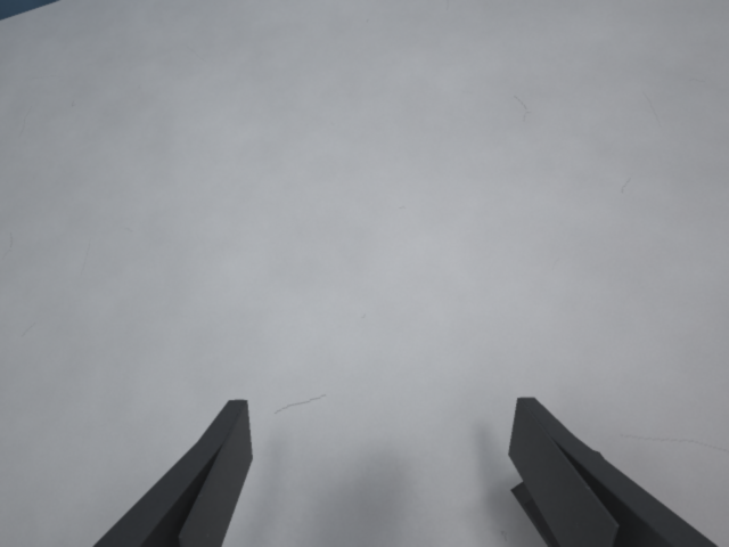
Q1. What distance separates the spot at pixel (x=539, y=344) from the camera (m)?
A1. 0.15m

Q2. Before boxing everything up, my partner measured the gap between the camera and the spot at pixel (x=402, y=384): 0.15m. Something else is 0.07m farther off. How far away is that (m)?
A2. 0.22m

